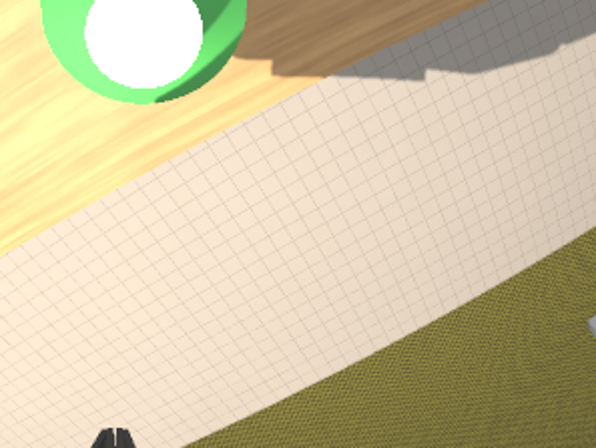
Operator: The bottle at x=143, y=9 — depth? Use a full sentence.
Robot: The bottle at x=143, y=9 is at a depth of 146 millimetres.
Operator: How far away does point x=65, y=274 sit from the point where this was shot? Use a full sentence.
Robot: Measured from the camera, point x=65, y=274 is 367 millimetres away.
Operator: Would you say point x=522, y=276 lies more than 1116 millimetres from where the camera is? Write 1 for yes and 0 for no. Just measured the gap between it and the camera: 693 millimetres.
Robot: 0
